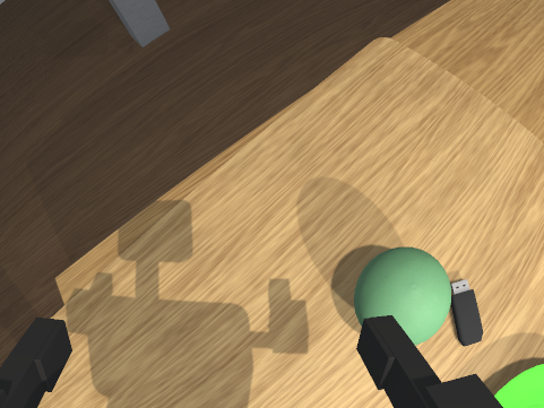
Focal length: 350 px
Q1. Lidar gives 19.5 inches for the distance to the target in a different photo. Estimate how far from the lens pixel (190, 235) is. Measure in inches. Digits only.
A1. 11.7

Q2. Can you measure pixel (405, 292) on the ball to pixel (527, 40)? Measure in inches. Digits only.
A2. 15.5

